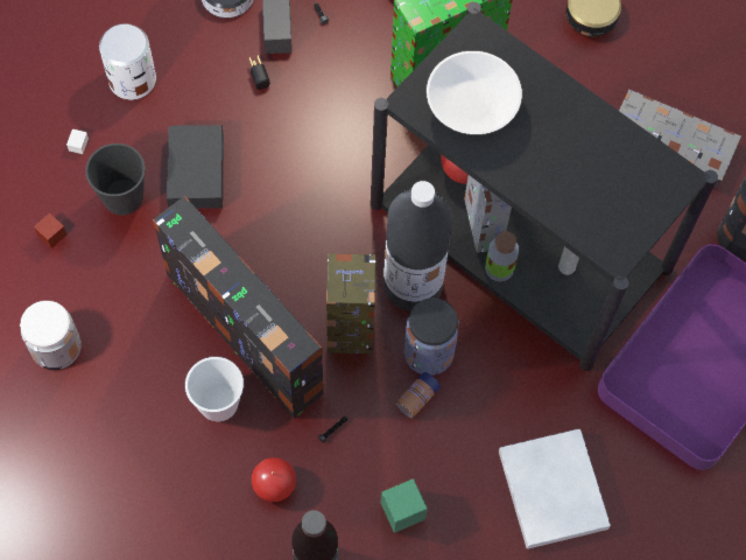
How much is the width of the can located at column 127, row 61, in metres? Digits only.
0.07
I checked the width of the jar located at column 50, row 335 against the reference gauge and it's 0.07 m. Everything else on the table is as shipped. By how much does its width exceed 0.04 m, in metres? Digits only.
0.03
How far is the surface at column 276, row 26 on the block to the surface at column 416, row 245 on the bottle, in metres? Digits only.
0.52
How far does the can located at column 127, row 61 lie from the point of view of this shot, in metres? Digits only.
2.27
